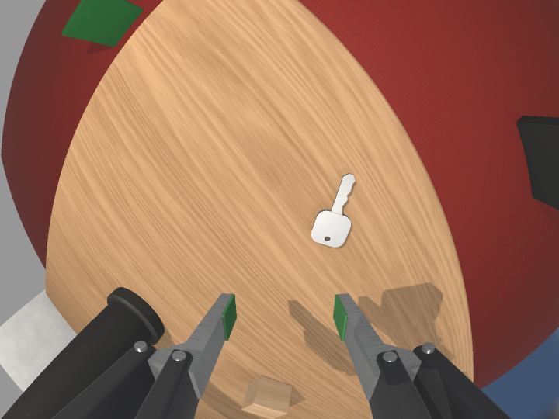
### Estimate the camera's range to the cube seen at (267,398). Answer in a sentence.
Along the camera's viewing axis, the cube seen at (267,398) is 0.199 m out.

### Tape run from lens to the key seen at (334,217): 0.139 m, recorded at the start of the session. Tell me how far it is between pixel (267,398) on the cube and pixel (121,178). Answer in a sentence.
Measured point to point, pixel (267,398) on the cube and pixel (121,178) are 0.293 m apart.

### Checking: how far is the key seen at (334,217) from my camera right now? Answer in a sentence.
Along the camera's viewing axis, the key seen at (334,217) is 0.139 m out.

